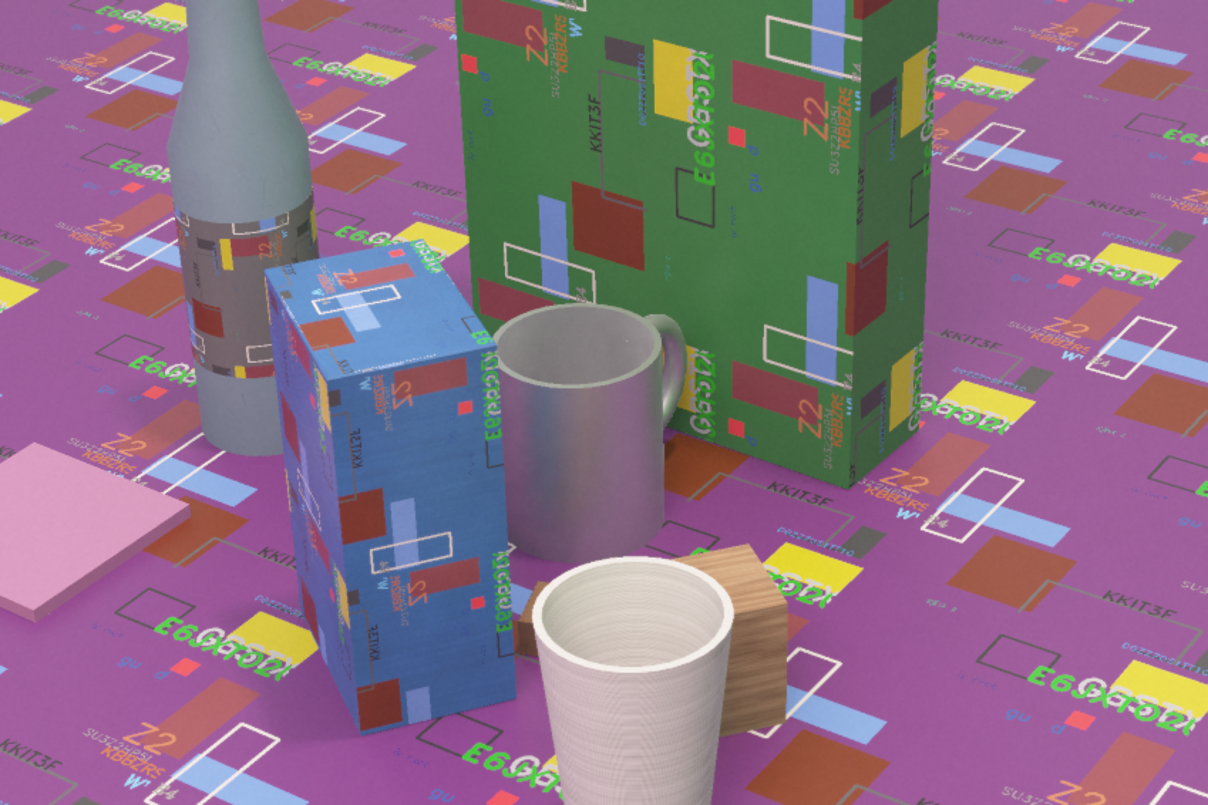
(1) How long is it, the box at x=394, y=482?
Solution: Somewhere around 7.1 inches.
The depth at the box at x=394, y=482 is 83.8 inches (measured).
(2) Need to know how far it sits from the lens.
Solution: 83.8 inches, going by the figure you gave.
